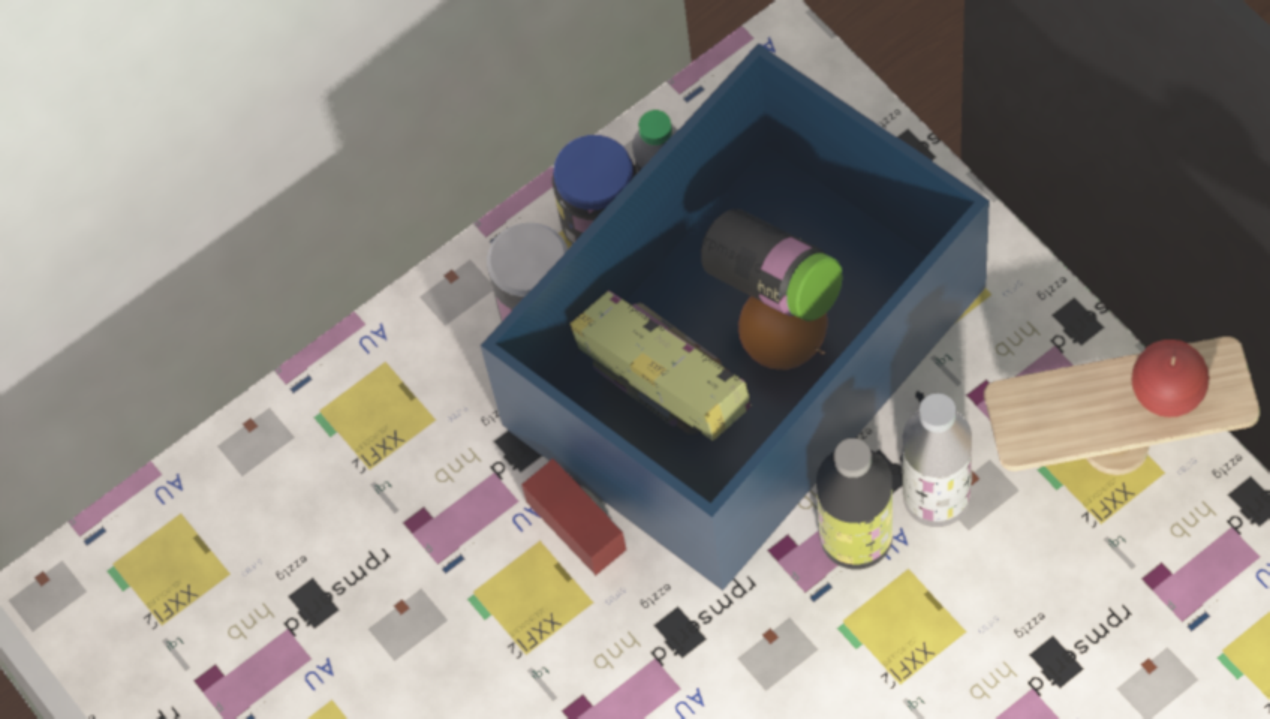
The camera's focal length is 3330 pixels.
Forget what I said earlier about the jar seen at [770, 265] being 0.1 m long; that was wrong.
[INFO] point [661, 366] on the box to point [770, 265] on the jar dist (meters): 0.13
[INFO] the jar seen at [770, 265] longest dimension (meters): 0.13
